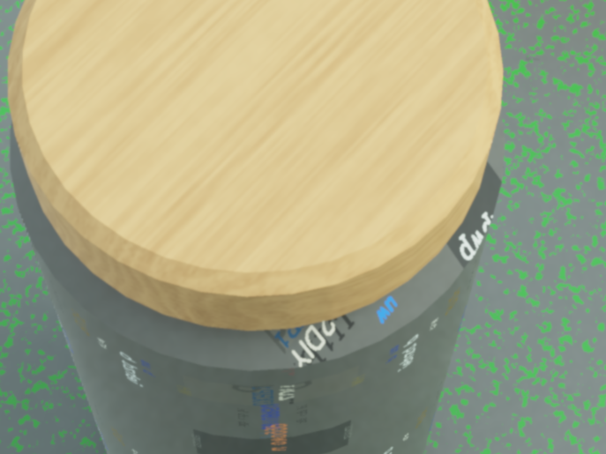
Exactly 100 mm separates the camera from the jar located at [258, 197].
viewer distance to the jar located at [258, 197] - 100 mm.
